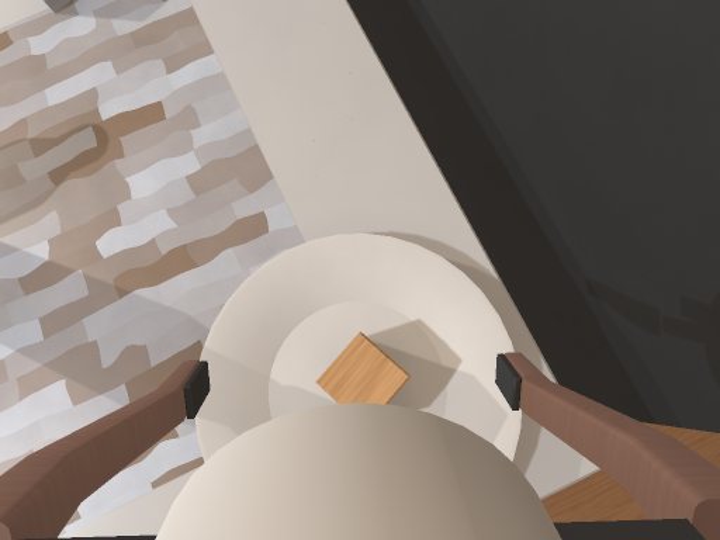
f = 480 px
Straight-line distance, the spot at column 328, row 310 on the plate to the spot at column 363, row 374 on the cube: 6cm.
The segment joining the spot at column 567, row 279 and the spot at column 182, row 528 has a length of 39cm.
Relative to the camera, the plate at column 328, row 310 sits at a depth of 32cm.
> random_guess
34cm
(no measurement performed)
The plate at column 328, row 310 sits 32cm from the camera.
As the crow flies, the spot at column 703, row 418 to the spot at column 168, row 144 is 41cm.
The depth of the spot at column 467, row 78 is 41cm.
